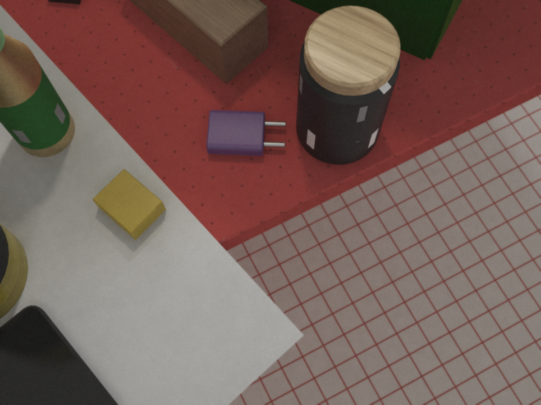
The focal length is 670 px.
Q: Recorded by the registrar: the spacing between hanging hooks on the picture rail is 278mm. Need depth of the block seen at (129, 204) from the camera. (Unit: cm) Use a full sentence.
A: Relative to the camera, the block seen at (129, 204) sits at a depth of 52.1 centimeters.
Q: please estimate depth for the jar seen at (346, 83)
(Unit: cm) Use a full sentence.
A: The camera depth at the jar seen at (346, 83) is 43.5 centimeters.
